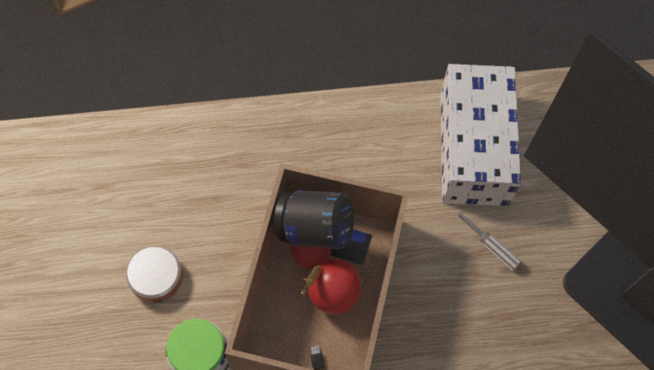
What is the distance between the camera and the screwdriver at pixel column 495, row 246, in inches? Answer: 52.8 inches
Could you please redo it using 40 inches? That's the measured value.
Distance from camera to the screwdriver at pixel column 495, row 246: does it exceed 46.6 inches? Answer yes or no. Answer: No
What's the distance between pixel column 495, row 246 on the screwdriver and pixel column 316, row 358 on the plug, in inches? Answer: 10 inches
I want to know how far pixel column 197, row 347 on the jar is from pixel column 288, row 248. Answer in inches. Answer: 7.4 inches
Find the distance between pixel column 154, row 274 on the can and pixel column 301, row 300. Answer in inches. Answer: 6.9 inches
